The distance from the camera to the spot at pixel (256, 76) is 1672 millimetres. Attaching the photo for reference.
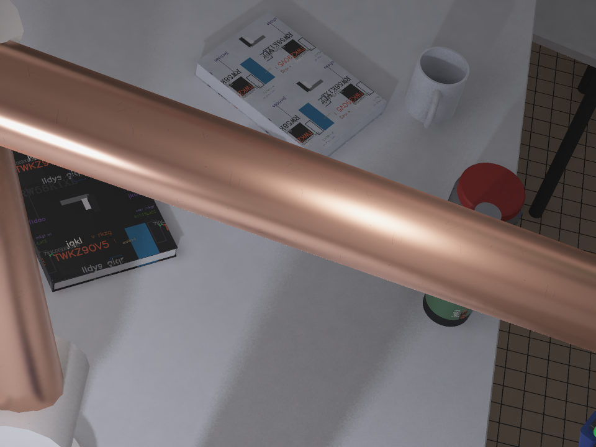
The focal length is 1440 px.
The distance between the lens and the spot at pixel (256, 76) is 1672 millimetres.
